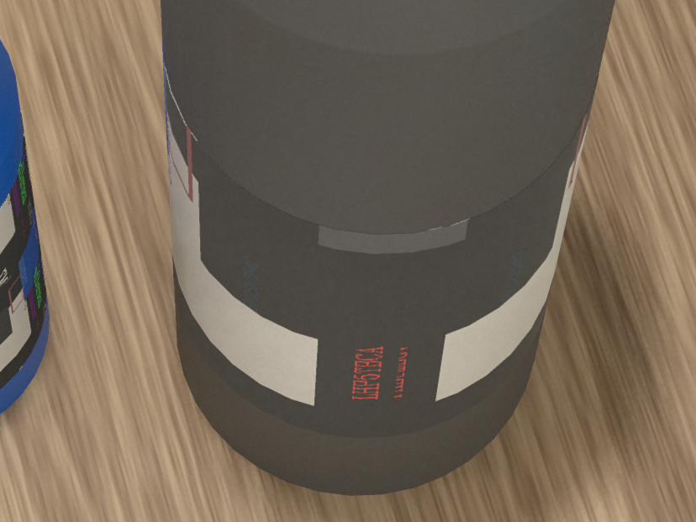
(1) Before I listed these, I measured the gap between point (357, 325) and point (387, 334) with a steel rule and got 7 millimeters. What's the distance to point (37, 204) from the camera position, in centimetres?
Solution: Around 68.9cm
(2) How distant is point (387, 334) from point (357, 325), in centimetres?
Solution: 0.7cm
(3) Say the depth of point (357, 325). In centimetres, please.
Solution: Around 58.2cm
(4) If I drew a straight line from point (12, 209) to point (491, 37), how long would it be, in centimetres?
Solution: Around 14.3cm
